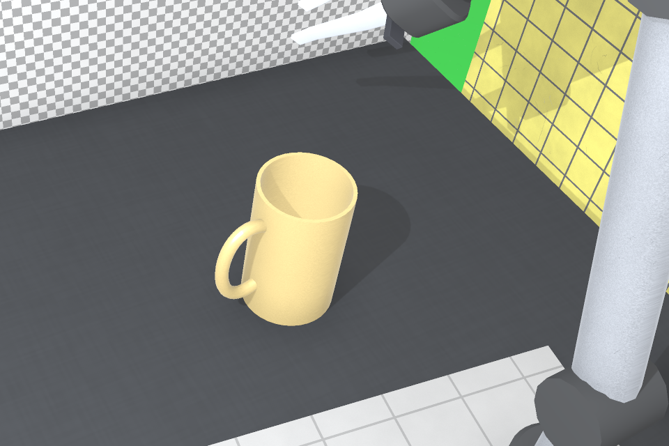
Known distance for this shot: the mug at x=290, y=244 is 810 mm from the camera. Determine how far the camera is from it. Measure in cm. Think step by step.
Distance from the camera: about 81.0 cm (your figure)
Answer: 81.0 cm
